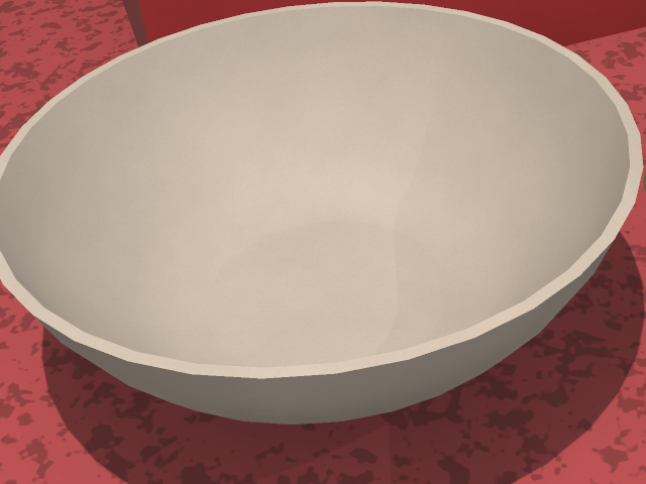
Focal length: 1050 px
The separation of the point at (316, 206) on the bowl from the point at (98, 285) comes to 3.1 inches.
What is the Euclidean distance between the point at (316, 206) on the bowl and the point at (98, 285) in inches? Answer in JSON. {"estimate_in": 3.1}
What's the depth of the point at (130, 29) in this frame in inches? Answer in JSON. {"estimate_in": 18.2}
